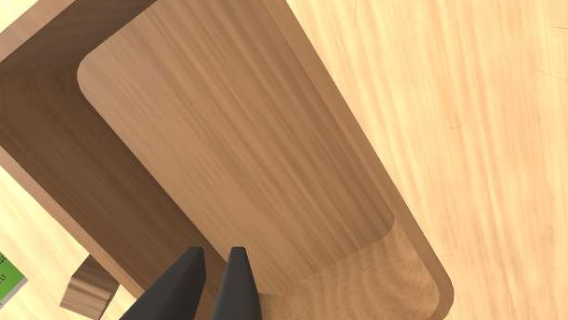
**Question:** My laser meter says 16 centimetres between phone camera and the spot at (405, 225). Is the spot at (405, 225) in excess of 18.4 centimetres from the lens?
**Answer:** no

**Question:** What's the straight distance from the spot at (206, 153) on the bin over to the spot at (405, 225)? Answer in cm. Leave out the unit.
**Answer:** 12.8

